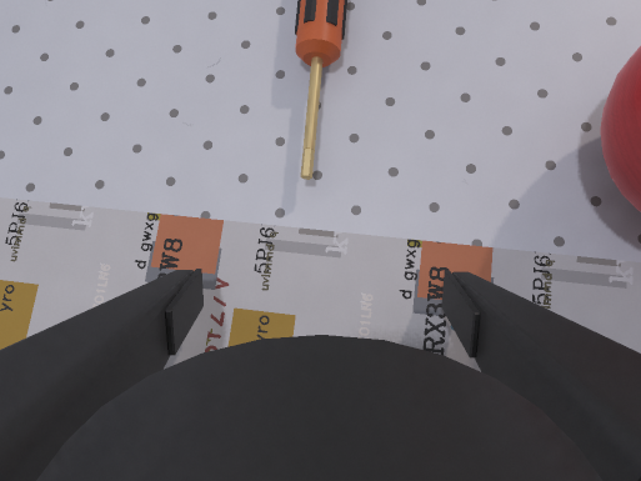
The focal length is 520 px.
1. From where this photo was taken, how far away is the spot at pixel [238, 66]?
7.8in.
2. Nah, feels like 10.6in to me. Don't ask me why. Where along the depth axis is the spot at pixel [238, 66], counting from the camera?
7.8in.
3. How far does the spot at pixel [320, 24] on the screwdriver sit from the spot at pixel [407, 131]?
1.9in.
